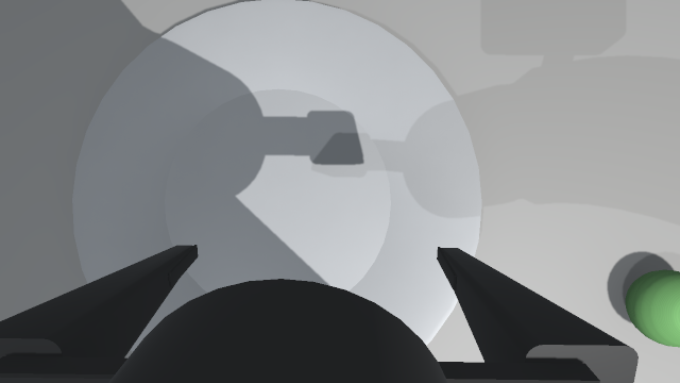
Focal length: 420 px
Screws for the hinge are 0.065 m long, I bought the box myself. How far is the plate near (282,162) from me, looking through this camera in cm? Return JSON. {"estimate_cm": 27.4}
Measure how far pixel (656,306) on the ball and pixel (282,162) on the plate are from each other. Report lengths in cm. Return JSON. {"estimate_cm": 23}
